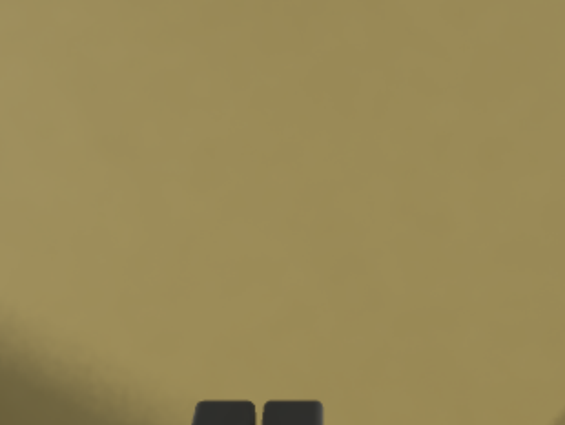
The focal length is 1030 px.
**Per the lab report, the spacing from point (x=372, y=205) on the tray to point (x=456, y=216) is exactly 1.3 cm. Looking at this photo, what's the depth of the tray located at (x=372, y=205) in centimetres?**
15.6

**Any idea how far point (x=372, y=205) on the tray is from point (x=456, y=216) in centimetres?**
1.3

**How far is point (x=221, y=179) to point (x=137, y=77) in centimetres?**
1.9

